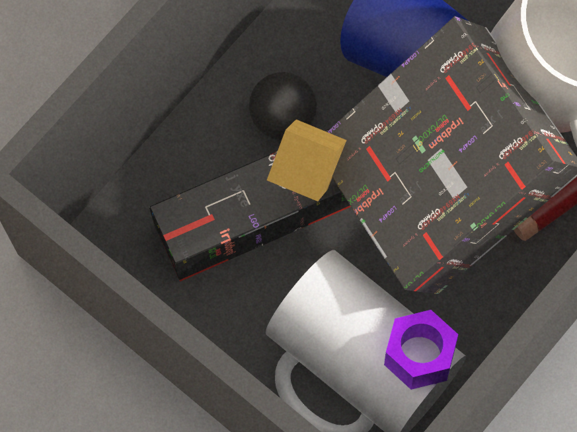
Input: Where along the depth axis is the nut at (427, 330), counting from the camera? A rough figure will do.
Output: 1.3 m.
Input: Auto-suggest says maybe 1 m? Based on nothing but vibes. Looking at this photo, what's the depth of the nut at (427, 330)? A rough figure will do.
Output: 1.3 m.
